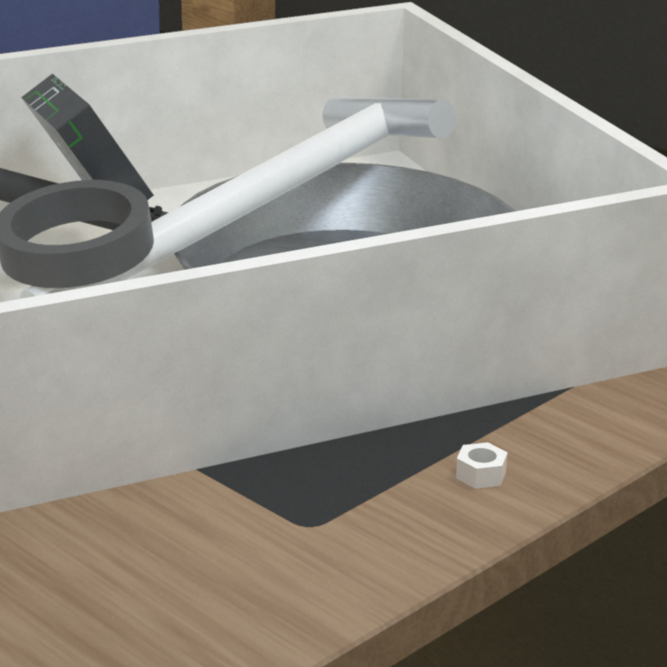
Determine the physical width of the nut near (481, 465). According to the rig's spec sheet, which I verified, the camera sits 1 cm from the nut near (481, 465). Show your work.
1 cm can't be right, so I'll go by the picture.
Distance from the camera ≈ 102.5 cm
Edges: (457, 464), (505, 467)
Span in the image = √((505 − 457)² + (467 − 464)²) = 48 px
Focal length ≈ 1840 px
Actual span = distance from the camera × span in the image ÷ focal length = 102.5 × 48 ÷ 1840 = 2.7 cm
